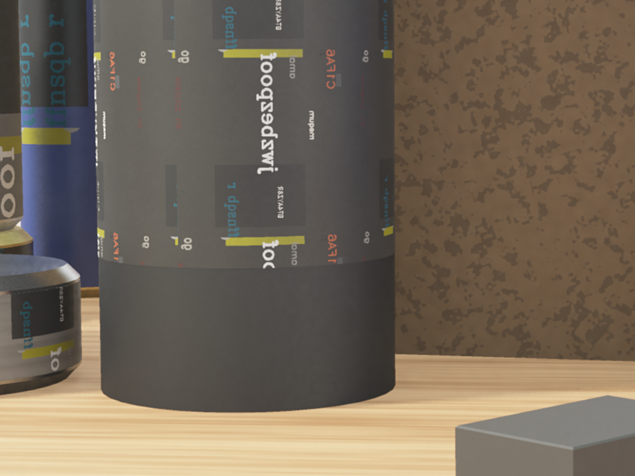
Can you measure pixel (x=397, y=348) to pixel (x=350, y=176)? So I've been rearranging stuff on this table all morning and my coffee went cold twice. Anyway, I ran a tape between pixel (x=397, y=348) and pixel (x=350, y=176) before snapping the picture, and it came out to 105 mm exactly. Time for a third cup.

105 mm.

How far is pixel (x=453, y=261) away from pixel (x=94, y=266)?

About 205 mm.

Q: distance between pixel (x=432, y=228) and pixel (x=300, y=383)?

About 105 mm.

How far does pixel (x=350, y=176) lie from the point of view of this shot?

About 461 mm.

